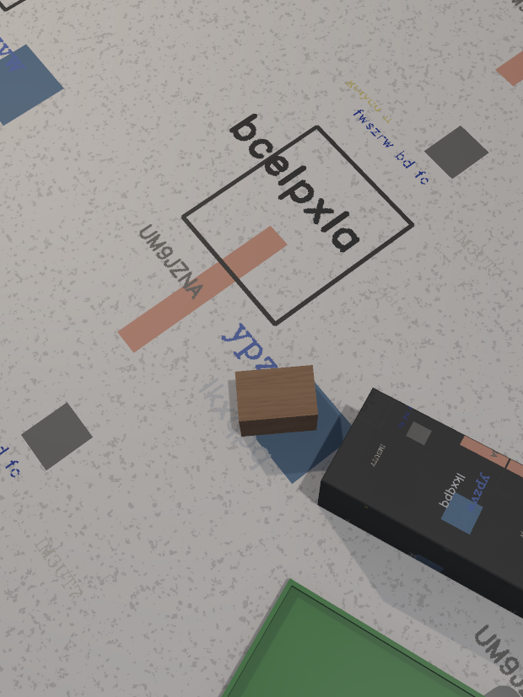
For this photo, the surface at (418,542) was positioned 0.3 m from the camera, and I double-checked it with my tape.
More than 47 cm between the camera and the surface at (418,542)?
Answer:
No
